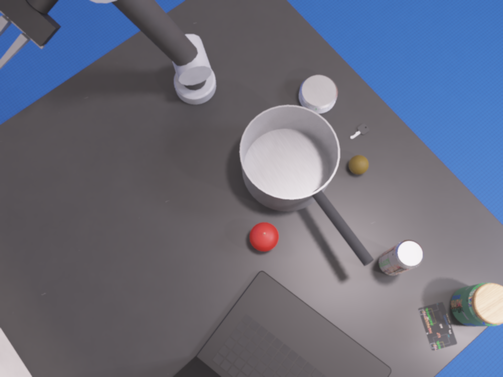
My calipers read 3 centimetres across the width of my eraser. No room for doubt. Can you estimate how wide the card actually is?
5.2 centimetres
